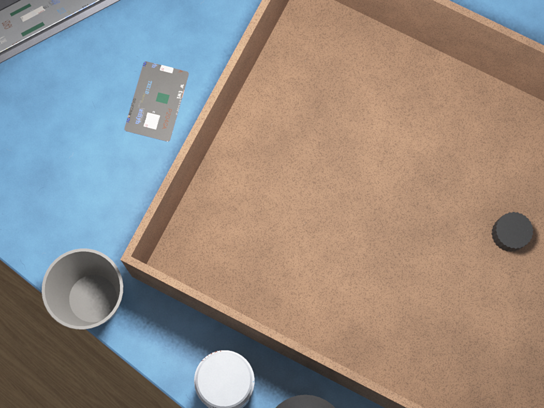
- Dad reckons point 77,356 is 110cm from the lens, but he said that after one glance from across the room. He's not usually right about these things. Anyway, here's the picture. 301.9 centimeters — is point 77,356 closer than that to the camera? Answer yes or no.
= yes
